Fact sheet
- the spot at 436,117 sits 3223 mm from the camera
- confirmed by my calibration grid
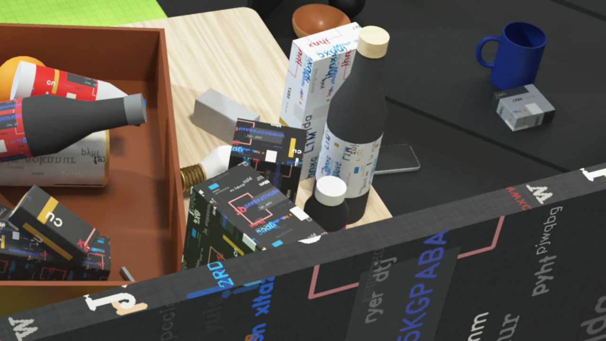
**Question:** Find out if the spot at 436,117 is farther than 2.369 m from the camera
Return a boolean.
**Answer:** True

